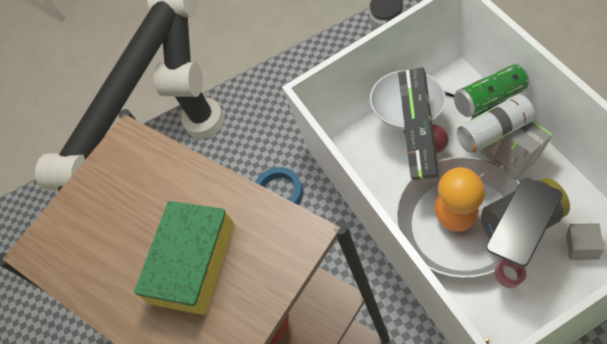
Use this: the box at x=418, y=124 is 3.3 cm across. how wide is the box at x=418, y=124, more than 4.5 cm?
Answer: no
